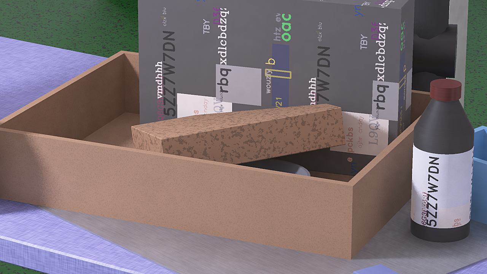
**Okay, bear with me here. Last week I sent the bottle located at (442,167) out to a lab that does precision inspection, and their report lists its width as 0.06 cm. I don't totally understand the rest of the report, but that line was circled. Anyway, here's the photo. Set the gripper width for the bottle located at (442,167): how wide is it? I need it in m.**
0.06 cm can't be right. It looks like about 0.06 metres.

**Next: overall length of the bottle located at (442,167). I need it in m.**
Somewhere around 0.16 metres.

